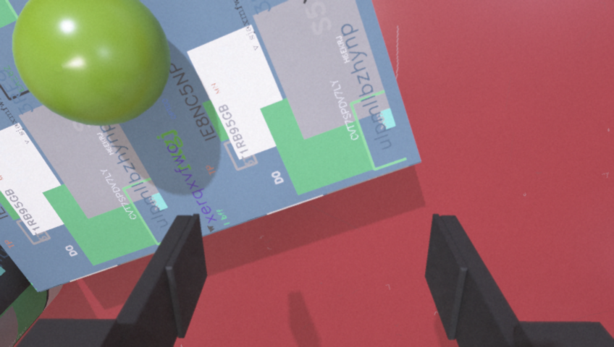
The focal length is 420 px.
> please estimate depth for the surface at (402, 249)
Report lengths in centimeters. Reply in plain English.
The z-distance from the camera to the surface at (402, 249) is 21.7cm.
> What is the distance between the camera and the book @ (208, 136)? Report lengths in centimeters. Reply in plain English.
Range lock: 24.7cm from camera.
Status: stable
The camera sees the book @ (208, 136) at a depth of 24.7cm.
